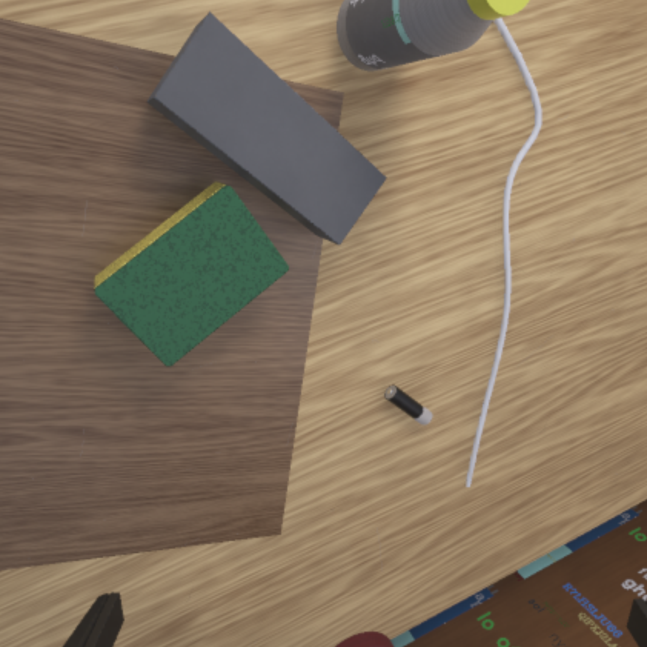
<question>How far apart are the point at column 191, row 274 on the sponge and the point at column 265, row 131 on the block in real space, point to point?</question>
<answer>0.096 metres.</answer>
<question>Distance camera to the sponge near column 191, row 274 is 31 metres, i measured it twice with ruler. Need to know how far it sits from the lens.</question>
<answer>31 metres can't be right. It looks like about 0.342 metres.</answer>
